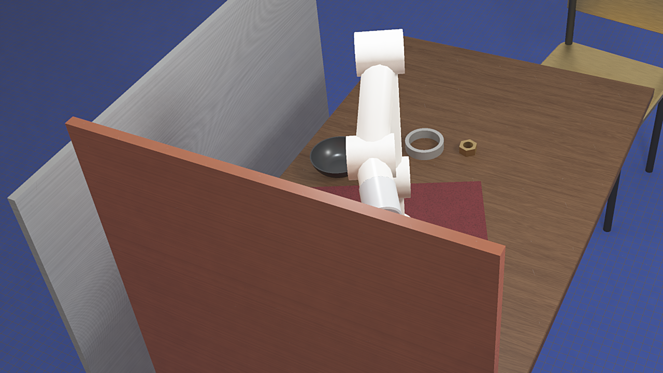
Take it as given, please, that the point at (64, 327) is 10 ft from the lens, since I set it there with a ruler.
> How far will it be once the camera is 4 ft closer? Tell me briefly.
That comes to 6 ft.
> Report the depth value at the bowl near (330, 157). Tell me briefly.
Measured from the camera, the bowl near (330, 157) is 7 ft away.
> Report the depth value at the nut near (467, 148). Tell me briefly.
In camera coordinates, the nut near (467, 148) has a depth of 6.9 ft.
